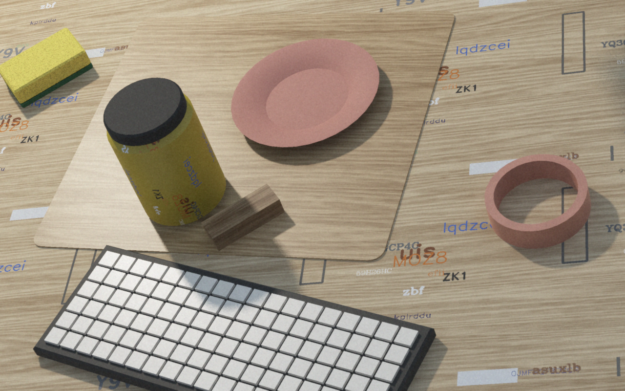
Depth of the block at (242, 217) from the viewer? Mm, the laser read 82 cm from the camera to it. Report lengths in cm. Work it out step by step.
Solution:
Depth = 82.0 cm (as stated)
Answer: 82.0 cm
